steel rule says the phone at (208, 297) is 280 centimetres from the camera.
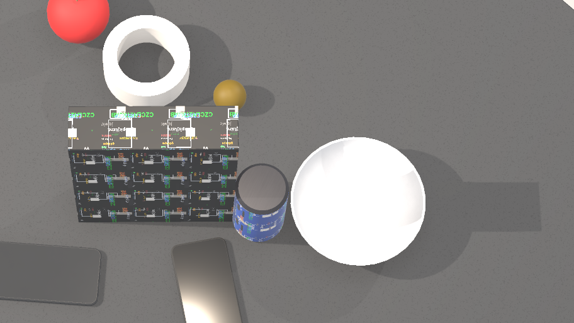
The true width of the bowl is 19 centimetres.
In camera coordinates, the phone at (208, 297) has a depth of 280 centimetres.
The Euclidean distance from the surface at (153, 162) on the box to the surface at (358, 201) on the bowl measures 38 centimetres.
